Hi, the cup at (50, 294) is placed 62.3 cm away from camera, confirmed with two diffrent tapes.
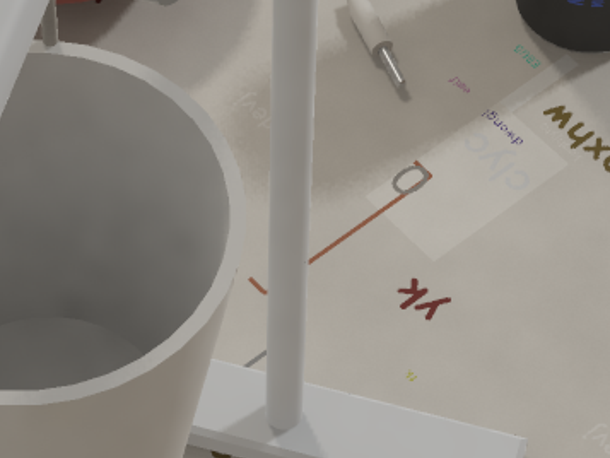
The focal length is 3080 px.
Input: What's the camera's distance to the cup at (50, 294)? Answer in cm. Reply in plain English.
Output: The depth at the cup at (50, 294) is 62.3 centimeters.
